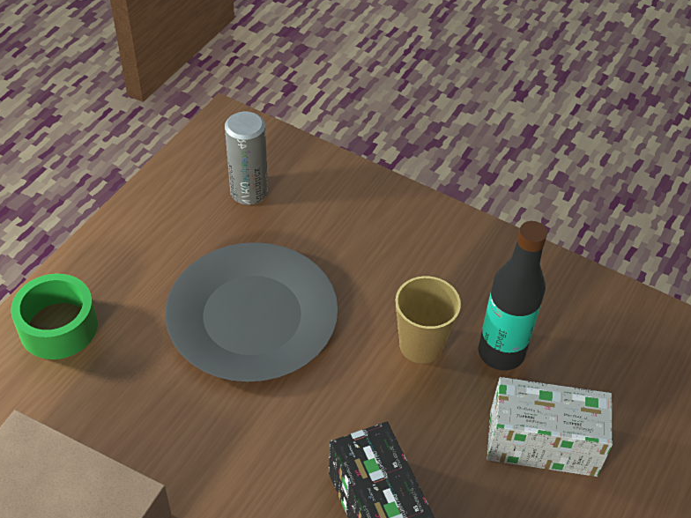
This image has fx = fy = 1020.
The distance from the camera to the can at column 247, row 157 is 53 inches.
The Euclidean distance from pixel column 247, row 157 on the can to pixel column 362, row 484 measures 19 inches.
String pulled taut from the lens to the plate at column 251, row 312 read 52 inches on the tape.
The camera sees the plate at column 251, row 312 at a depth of 52 inches.
